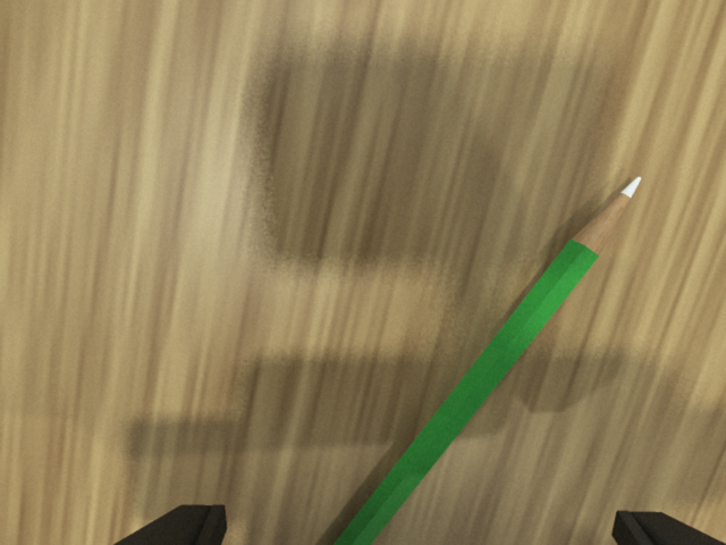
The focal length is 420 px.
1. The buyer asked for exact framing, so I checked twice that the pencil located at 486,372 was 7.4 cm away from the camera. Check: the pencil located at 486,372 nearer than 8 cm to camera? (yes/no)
Yes
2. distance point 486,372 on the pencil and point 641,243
3.7 cm
